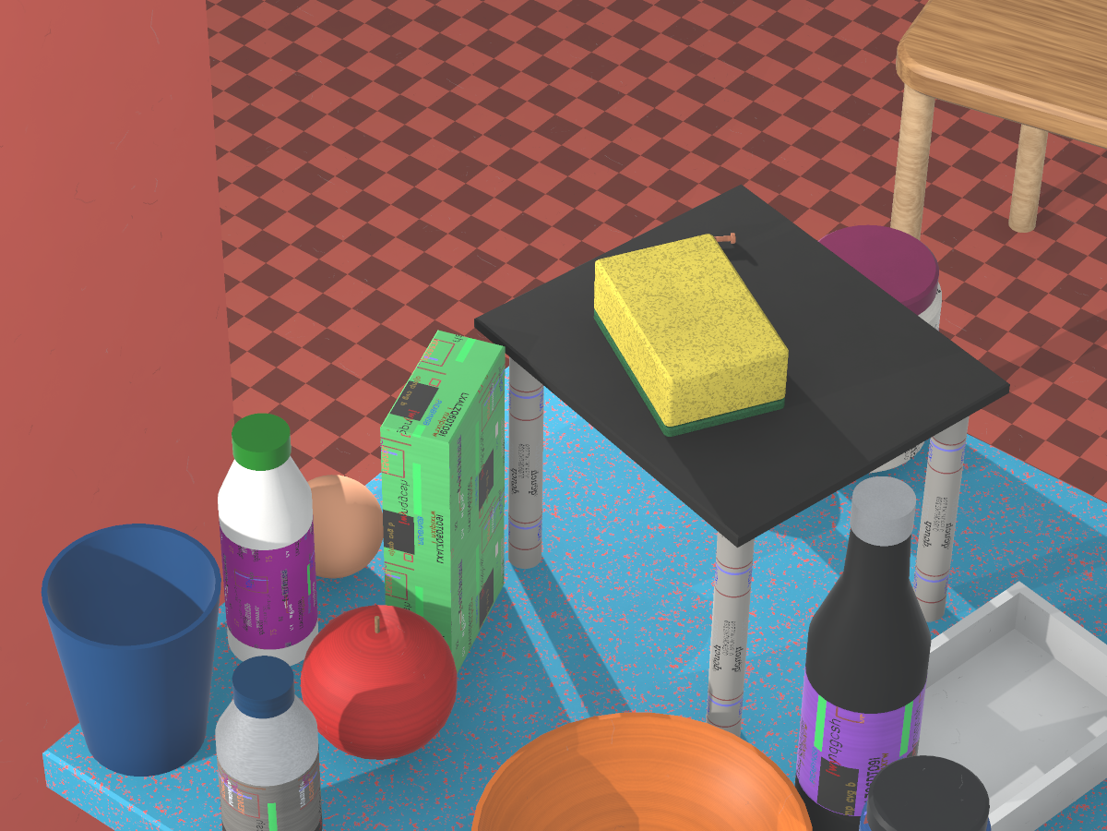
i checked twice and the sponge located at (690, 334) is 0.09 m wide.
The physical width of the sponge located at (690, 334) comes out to 0.09 m.
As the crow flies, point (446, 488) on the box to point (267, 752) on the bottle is 0.2 m.
